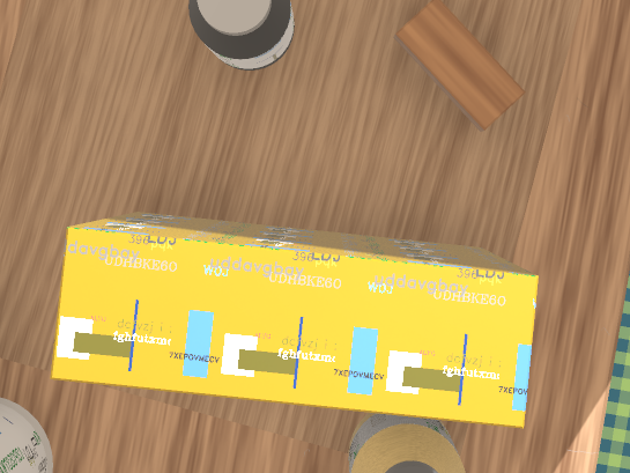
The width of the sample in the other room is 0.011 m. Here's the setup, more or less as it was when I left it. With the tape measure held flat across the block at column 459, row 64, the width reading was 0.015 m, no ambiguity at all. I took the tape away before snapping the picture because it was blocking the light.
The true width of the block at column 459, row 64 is 0.015 m.
